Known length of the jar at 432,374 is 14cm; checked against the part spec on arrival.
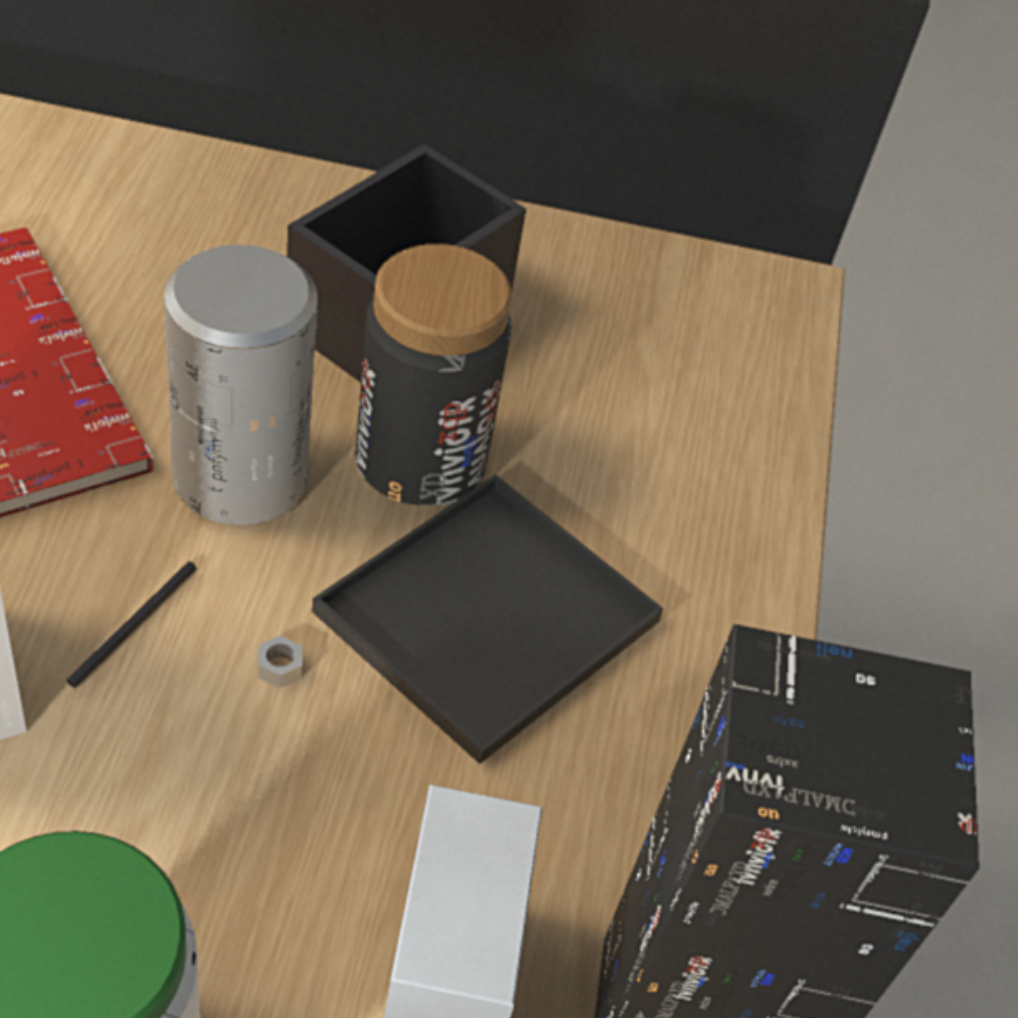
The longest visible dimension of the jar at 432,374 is 14cm.
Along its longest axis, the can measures 15cm.
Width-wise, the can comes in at 7.2cm.
